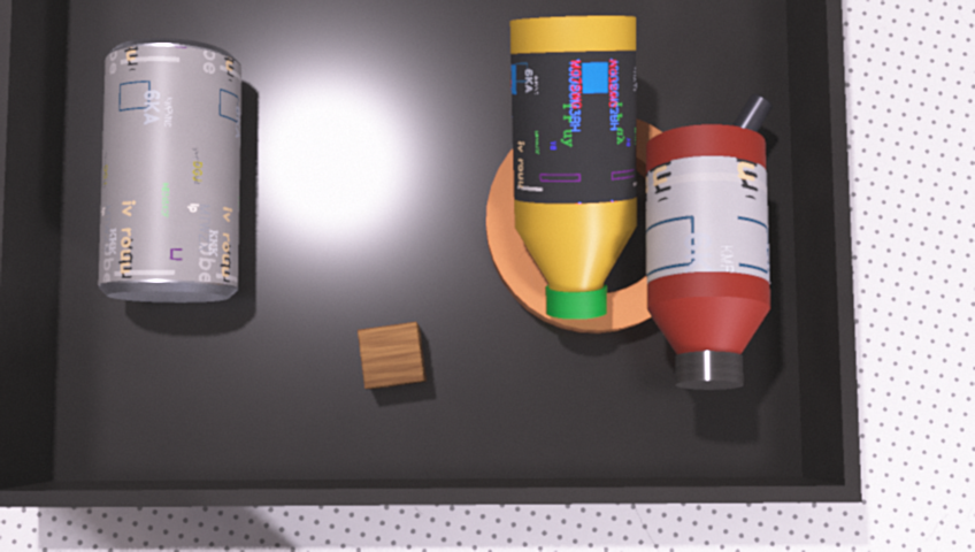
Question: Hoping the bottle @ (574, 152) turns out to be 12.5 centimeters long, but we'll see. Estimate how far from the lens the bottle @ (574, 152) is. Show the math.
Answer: Physical size ≈ 14.0 cm
Edge pixels: (572, 17), (575, 319)
Size in the image = √((575 − 572)² + (319 − 17)²) = 302 px
Focal length ≈ 1180 px
Depth = focal length × physical size / size in the image = 1180 × 14.0 / 302 = 54.7 cm
